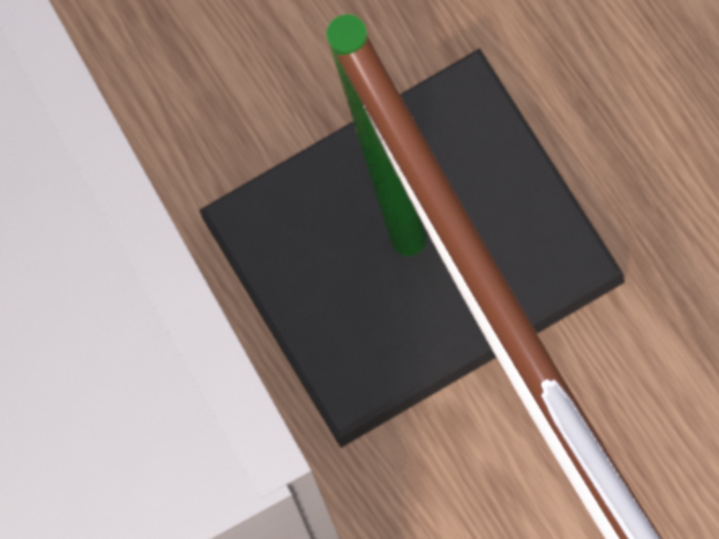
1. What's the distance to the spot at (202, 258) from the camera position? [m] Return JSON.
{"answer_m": 1.82}
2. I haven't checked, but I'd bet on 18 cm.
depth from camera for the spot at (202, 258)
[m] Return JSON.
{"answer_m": 1.82}
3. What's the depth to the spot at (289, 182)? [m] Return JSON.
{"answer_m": 1.81}
